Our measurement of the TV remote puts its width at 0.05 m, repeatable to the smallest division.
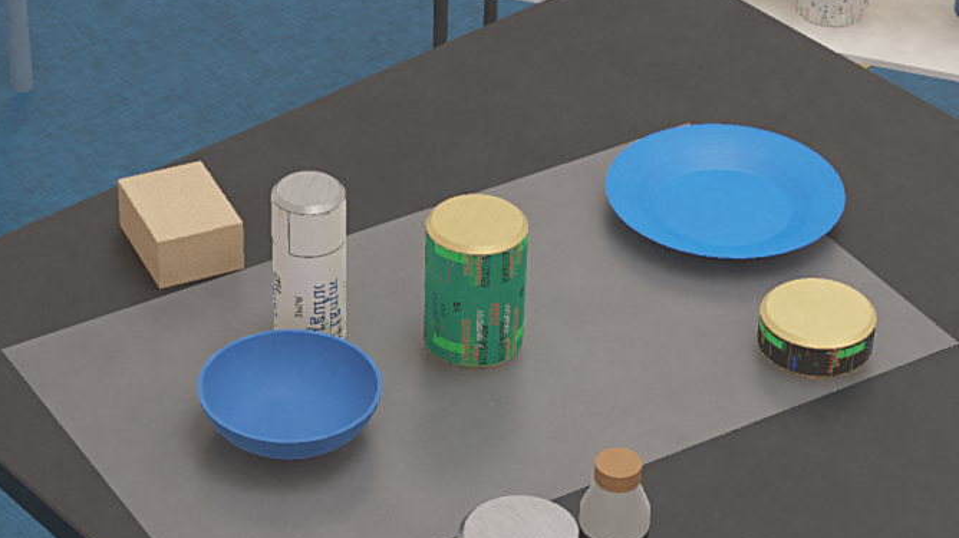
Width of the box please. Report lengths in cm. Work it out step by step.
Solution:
Depth ≈ 221.6 cm
Edge pixels: (128, 236), (234, 211)
Span in the image = √((234 - 128)² + (236 - 211)²) = 109 px
Focal length ≈ 2890 px
Actual span = depth · span in the image / focal length = 221.6 · 109 / 2890 = 8.4 cm
